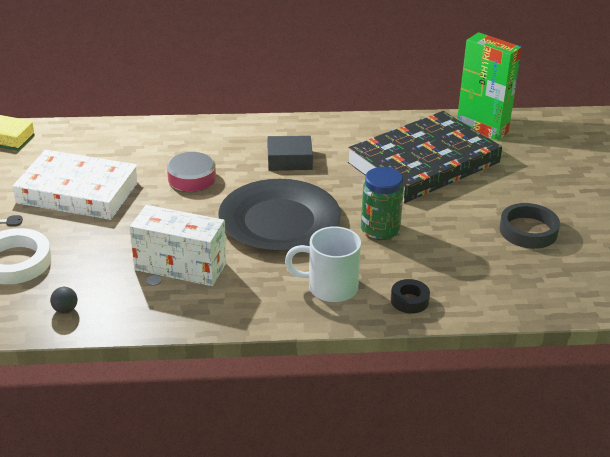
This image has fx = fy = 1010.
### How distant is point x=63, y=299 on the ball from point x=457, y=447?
~1.02 m

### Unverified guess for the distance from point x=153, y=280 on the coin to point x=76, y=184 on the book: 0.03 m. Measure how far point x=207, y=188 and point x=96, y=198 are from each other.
I'd say 0.2 m.

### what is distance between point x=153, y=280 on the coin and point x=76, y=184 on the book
That's roughly 0.26 m.

